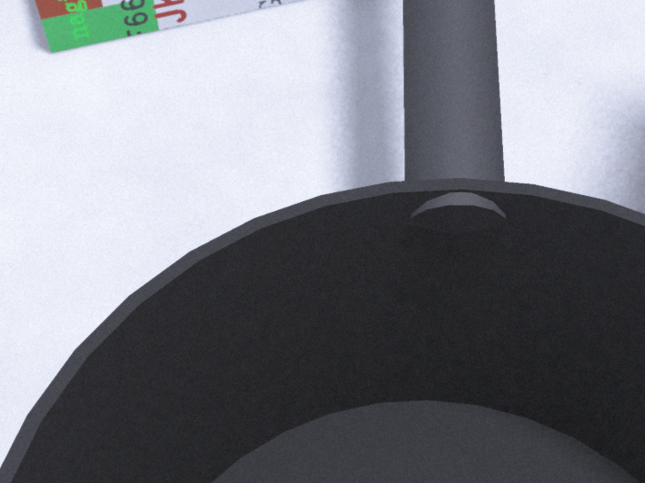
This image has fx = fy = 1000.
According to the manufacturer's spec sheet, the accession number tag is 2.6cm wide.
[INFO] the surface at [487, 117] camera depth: 21.7cm
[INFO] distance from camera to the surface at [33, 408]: 17.8cm
